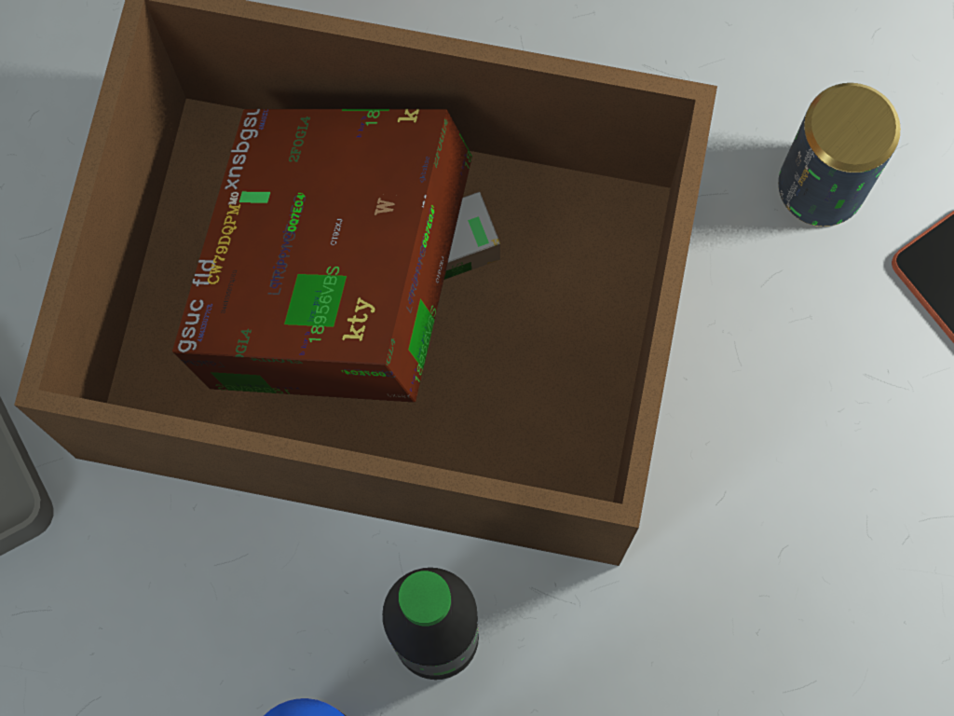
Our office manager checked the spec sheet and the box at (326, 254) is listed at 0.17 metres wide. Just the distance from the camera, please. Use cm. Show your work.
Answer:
True size = 17.0 cm (from the question)
Edge pixels: (210, 222), (443, 276)
Size in pixels = √((443 − 210)² + (276 − 222)²) = 239 px
Focal length ≈ 1740 px
Depth = focal length × true size ÷ size in pixels = 1740 × 17.0 ÷ 239 = 123.8 cm
